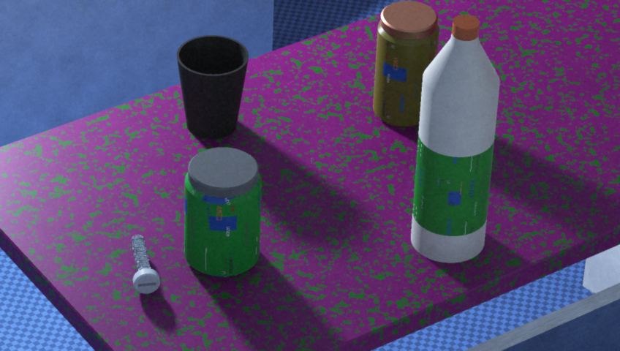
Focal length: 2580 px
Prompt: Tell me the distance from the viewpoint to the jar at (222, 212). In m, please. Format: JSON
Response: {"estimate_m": 2.94}

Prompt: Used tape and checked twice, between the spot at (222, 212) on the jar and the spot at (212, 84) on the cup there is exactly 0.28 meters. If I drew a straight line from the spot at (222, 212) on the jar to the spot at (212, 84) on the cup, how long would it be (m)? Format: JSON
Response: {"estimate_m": 0.28}

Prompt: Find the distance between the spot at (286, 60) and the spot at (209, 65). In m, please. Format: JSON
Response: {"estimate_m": 0.17}

